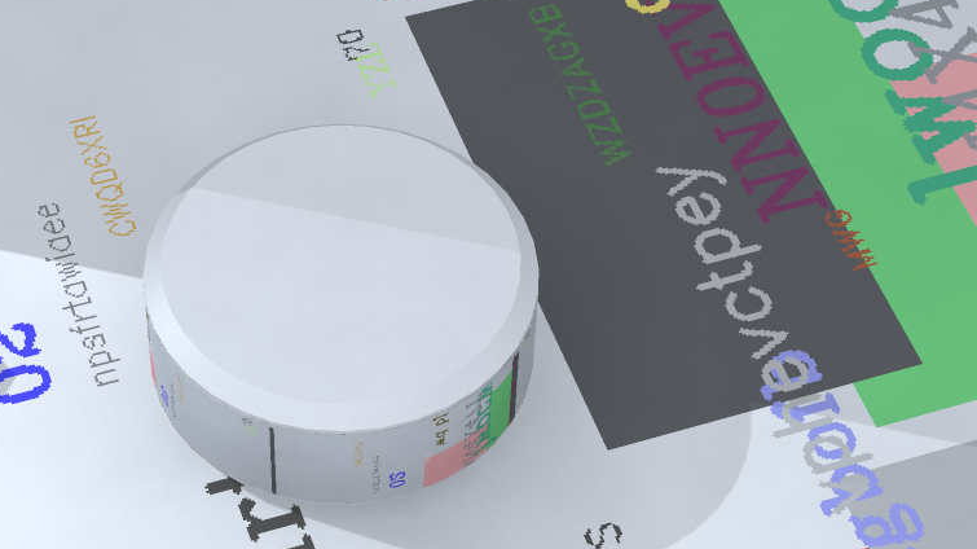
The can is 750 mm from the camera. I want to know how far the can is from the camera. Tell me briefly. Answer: 750 mm, as you mentioned.
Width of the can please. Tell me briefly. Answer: 100 mm wide.
